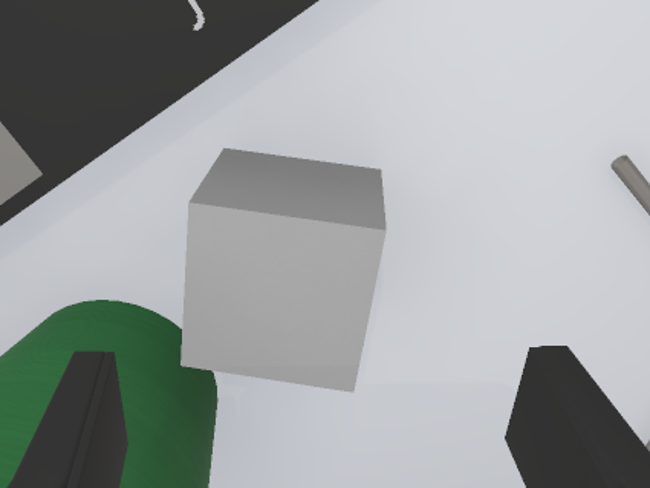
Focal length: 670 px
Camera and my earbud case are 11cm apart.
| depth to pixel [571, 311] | 17cm |
